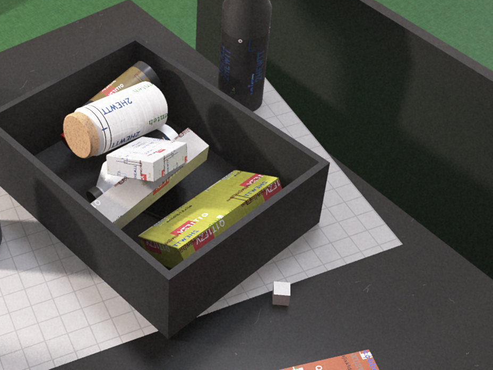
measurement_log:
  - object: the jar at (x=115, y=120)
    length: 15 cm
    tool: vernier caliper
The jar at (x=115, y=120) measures 7 cm across.
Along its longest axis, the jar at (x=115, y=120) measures 15 cm.
